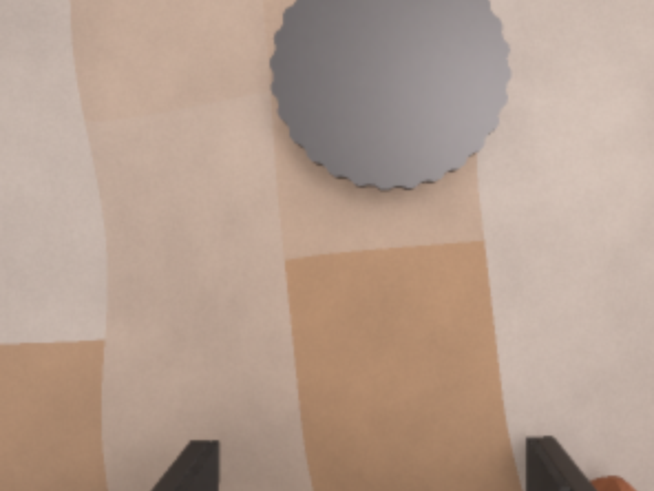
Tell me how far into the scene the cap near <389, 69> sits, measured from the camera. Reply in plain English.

The cap near <389, 69> has a depth from the camera of 147 mm.

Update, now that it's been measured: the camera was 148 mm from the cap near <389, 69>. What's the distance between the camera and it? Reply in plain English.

The distance from the camera to the cap near <389, 69> is 148 mm.

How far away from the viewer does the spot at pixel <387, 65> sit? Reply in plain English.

The camera sees the spot at pixel <387, 65> at a depth of 148 mm.

